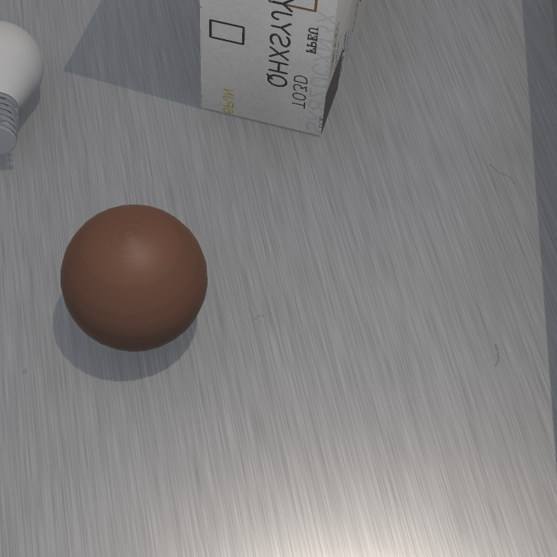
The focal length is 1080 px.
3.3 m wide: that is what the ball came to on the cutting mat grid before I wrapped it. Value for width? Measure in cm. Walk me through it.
3.3 m can't be right, so I'll go by the picture.
Distance ≈ 24.8 cm
Endpoints: (60, 278), (207, 278)
Size in pixels = 207 - 60 = 147 px
Actual size = distance × size in pixels / focal length = 24.8 × 147 / 1080 = 3.4 cm
